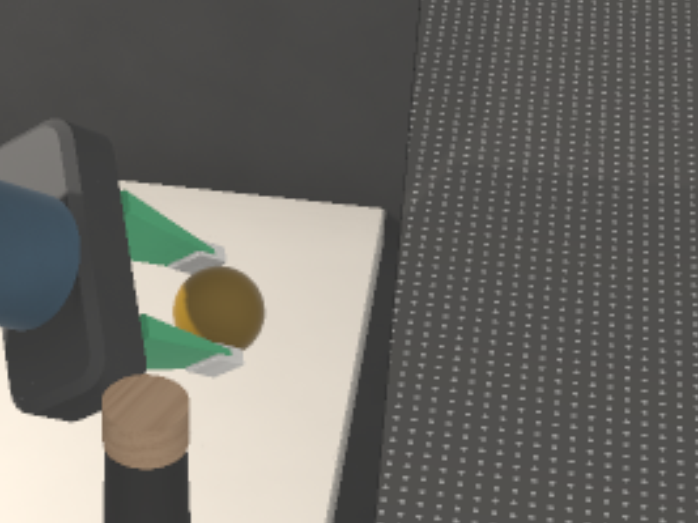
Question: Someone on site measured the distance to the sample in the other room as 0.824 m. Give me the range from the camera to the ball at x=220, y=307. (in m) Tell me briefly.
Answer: The ball at x=220, y=307 has a depth from the camera of 0.929 m.

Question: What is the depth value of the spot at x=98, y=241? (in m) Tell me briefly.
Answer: The spot at x=98, y=241 has a depth from the camera of 0.849 m.

